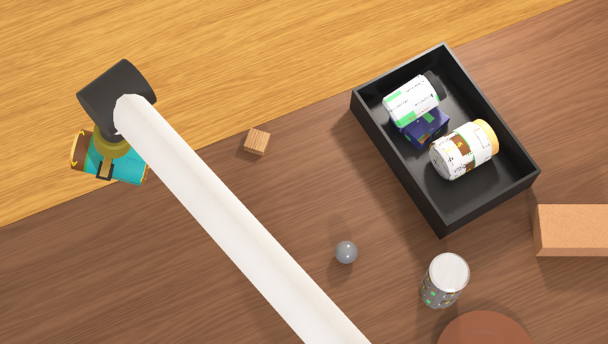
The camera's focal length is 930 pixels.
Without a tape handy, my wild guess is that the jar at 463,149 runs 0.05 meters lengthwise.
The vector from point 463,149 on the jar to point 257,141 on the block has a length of 0.37 meters.
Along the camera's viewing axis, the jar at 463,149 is 1.62 meters out.
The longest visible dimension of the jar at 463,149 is 0.12 meters.
